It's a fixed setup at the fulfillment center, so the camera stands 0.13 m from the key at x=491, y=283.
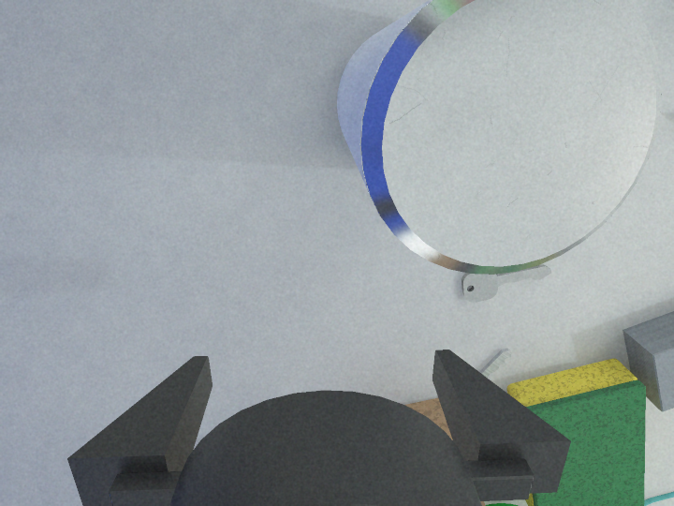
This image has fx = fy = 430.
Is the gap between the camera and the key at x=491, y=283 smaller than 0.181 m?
yes

